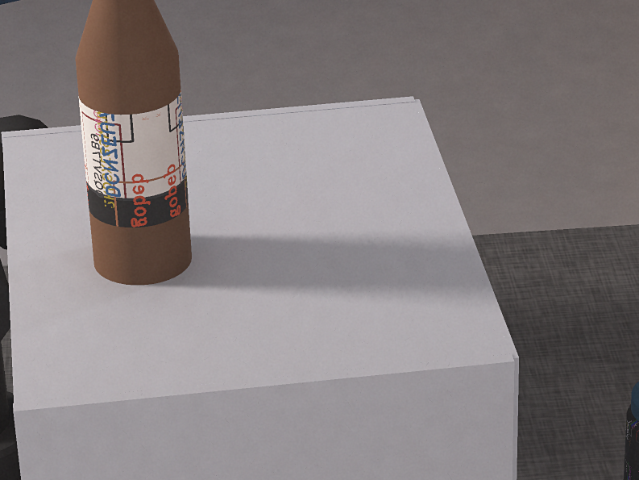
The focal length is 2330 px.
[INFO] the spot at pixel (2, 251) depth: 12.9 feet
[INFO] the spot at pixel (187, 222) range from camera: 4.6 feet
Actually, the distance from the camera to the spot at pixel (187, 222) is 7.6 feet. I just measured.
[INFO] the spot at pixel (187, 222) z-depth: 7.6 feet
